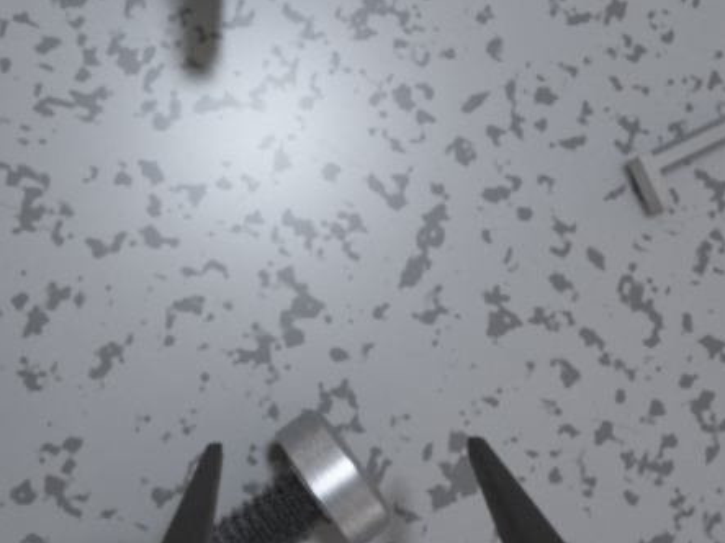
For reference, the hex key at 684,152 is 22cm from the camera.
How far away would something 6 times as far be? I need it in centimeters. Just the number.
132
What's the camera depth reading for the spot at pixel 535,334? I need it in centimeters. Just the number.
21.5
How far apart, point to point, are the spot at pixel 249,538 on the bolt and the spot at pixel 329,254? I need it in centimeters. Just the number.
7.3
